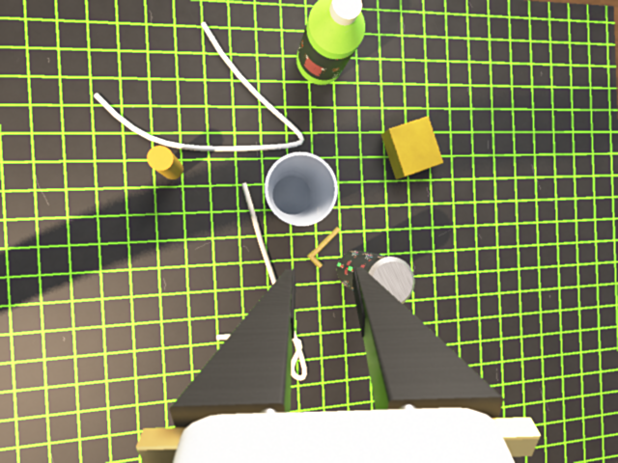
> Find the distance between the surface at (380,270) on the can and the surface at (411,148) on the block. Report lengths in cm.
20.1 cm
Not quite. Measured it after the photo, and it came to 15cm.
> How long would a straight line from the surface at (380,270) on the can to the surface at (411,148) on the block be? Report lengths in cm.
15 cm
